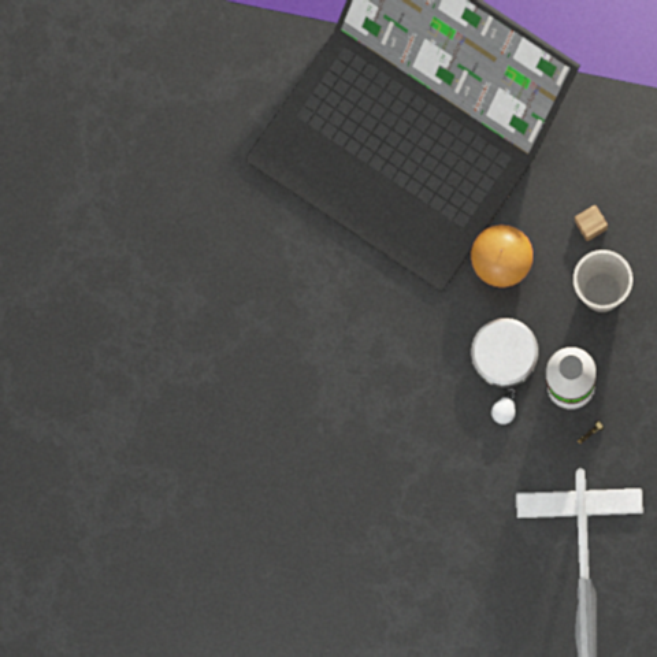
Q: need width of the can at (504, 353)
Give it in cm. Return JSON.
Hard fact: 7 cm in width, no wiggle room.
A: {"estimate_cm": 7}
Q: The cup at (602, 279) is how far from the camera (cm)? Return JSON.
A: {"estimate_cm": 388}
